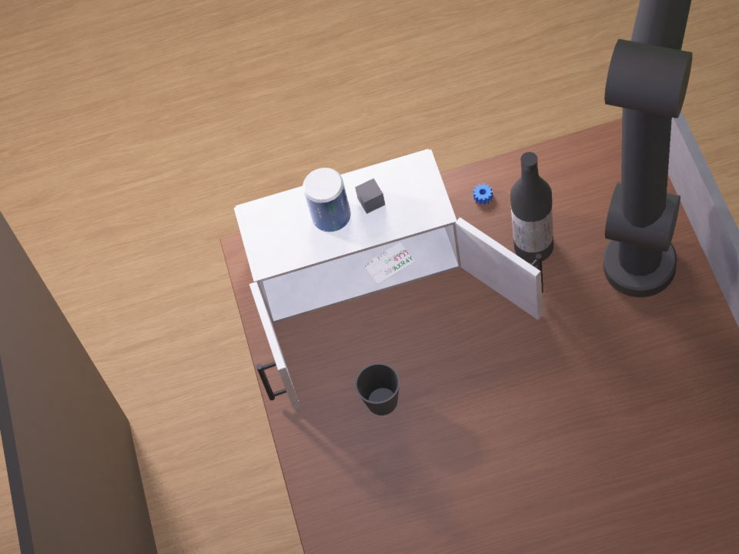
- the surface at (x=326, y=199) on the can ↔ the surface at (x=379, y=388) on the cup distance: 0.37 m
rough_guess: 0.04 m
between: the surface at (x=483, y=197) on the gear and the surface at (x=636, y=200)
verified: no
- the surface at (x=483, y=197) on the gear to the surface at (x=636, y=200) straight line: 0.44 m
